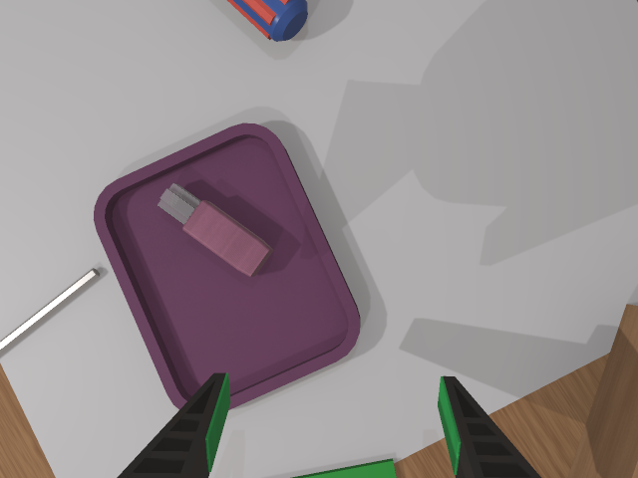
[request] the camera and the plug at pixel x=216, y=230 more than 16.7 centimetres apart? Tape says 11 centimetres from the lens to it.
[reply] No
